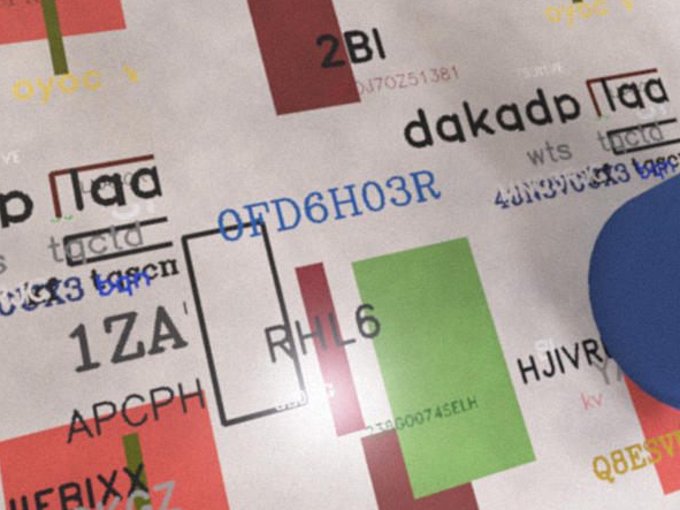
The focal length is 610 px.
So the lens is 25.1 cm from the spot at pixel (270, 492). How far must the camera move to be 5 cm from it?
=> 20.1 cm
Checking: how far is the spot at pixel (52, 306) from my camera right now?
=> 25.5 cm
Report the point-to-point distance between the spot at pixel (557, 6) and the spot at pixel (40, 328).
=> 30.5 cm
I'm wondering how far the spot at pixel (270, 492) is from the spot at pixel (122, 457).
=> 6.1 cm
